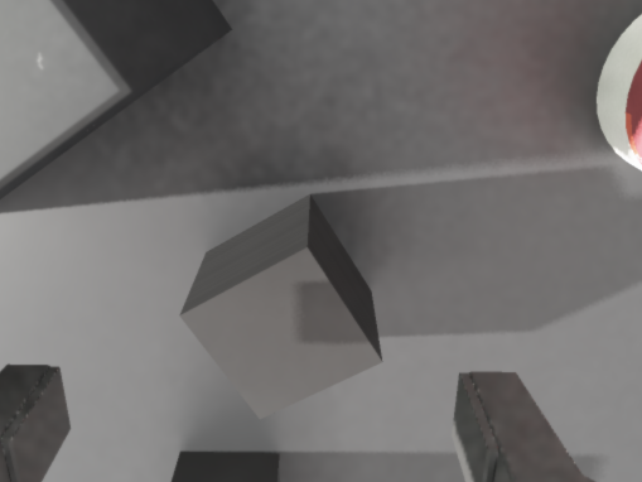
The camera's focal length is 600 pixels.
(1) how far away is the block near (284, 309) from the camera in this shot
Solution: Roughly 13.2cm.
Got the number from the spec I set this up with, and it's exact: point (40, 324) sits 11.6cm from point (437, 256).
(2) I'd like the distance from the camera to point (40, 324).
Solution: 17.3cm from the camera.
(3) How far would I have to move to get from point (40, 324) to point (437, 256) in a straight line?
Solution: It comes to 11.6cm.
